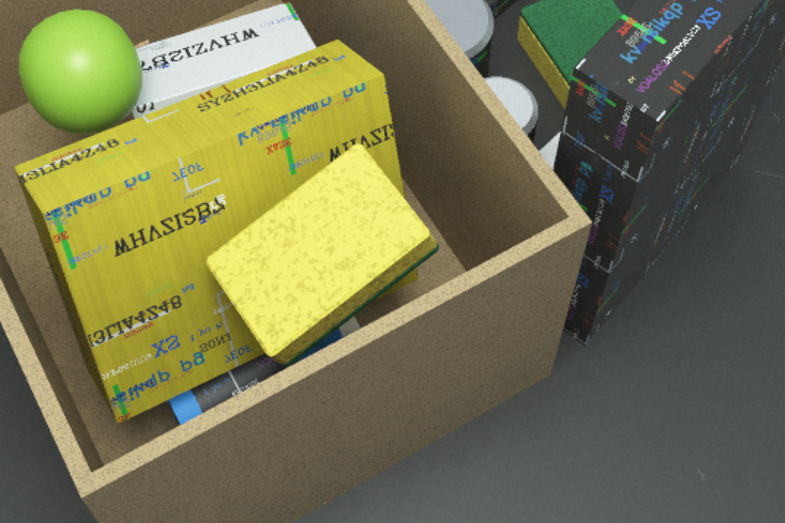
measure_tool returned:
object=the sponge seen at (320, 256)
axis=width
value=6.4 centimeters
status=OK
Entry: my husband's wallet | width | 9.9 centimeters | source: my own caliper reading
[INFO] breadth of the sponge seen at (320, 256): 6.4 centimeters
